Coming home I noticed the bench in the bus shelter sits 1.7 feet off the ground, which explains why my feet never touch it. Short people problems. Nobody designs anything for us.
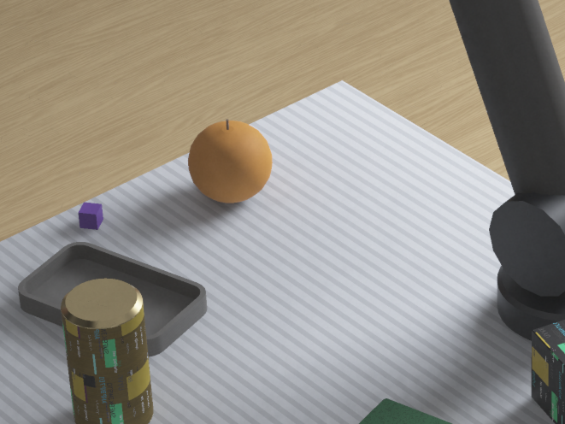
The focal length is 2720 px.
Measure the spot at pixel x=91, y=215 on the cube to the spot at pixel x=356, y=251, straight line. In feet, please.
0.8
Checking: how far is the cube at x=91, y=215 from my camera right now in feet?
8.1
